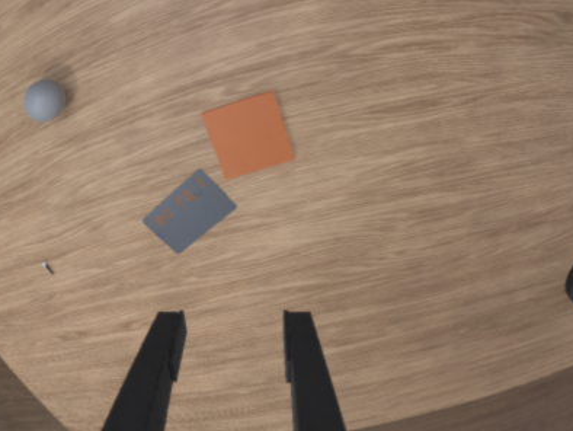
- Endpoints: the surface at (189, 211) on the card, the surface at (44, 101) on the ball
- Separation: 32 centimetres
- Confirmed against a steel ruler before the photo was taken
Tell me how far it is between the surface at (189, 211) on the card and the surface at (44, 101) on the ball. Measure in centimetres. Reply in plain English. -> 32 centimetres, going by the figure you gave.
